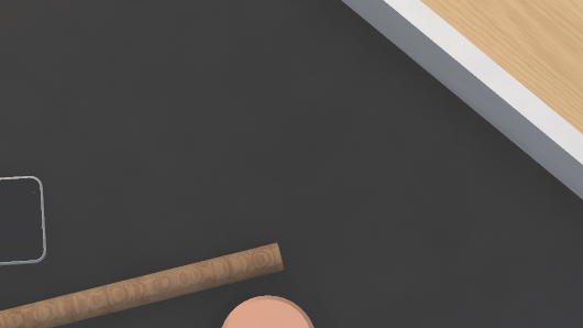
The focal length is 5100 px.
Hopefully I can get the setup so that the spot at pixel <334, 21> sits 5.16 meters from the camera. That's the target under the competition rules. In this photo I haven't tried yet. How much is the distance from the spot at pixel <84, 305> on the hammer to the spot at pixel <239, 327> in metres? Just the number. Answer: 0.14
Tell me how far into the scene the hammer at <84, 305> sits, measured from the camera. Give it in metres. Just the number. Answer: 4.43
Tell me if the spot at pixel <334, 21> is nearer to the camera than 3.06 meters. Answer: no
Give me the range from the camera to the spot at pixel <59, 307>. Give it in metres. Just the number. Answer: 4.43
